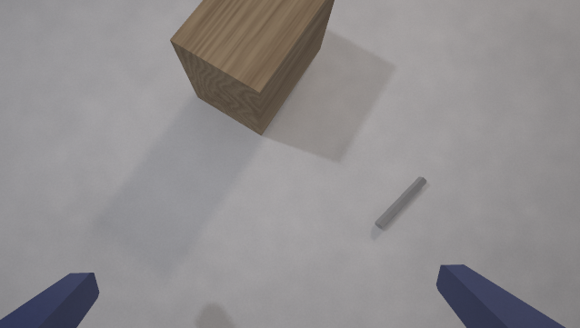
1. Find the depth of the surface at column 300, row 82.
14.8 cm
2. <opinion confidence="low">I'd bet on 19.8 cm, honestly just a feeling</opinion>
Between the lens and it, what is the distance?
14.8 cm
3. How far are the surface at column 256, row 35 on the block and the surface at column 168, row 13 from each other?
8.3 cm
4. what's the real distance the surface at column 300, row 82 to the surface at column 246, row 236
8.4 cm
